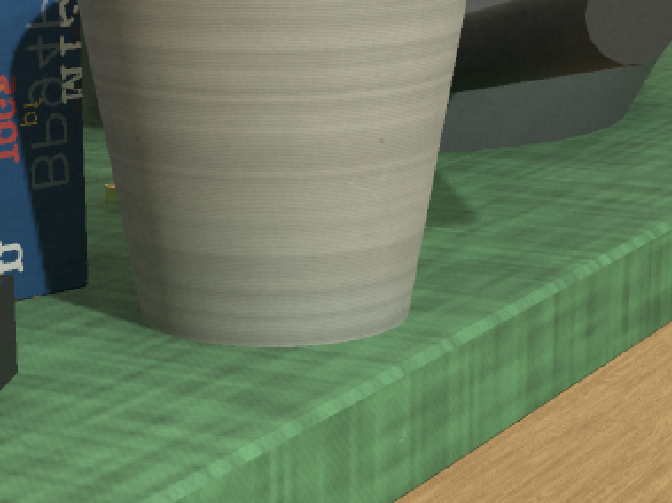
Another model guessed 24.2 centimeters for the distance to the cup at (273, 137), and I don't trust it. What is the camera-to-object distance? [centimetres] Roughly 42.7 centimeters from the viewpoint.
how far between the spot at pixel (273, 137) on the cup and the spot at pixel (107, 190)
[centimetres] I get 16.7 centimeters.
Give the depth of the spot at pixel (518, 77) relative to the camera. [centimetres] Maybe 54.7 centimeters.
